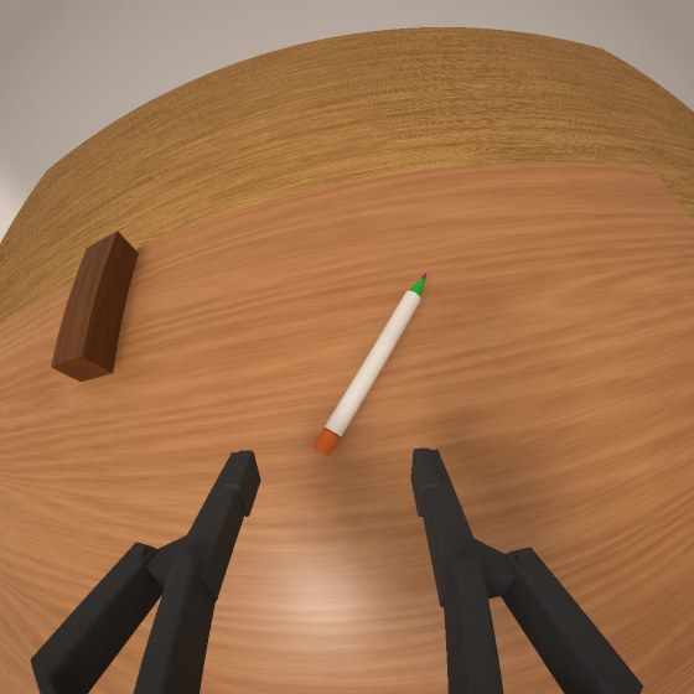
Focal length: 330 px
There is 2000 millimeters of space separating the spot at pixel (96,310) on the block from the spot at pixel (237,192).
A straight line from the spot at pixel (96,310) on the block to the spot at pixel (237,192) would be 2000 millimeters long.
